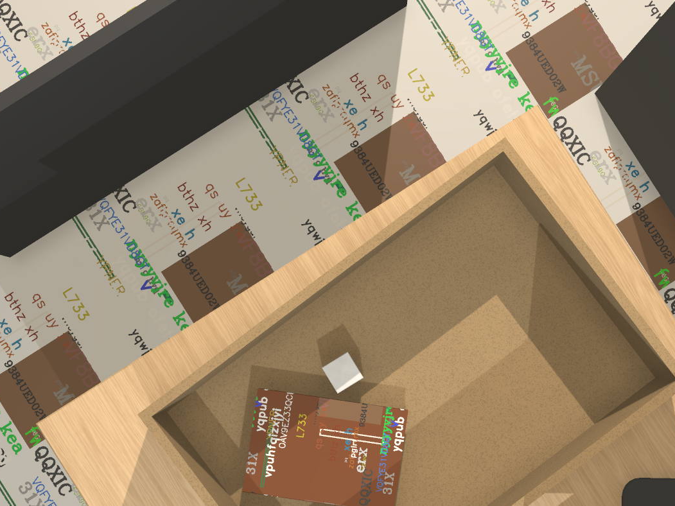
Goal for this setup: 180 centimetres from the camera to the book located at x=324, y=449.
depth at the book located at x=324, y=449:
302 centimetres
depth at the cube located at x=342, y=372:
302 centimetres
